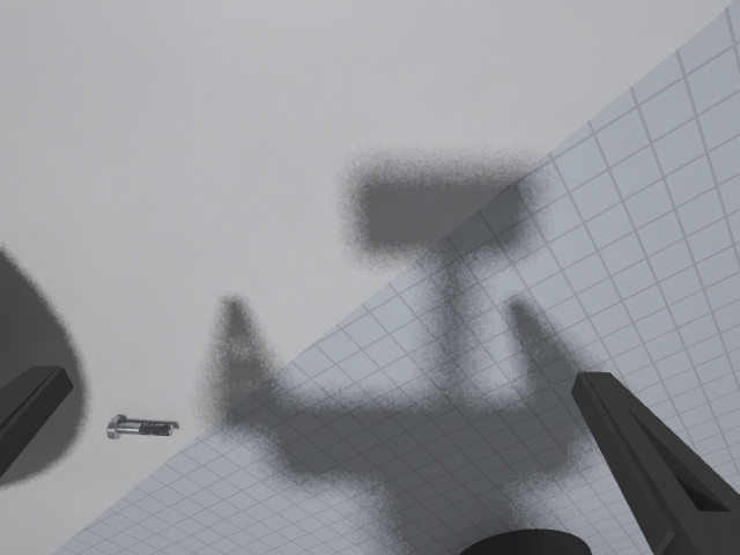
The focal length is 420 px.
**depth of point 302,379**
Point 302,379 has a depth from the camera of 0.183 metres.

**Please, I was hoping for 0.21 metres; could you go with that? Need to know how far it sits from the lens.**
Point 302,379 sits 0.183 metres from the camera.

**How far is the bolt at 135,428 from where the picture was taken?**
The camera is separated from the bolt at 135,428 by 0.187 metres.

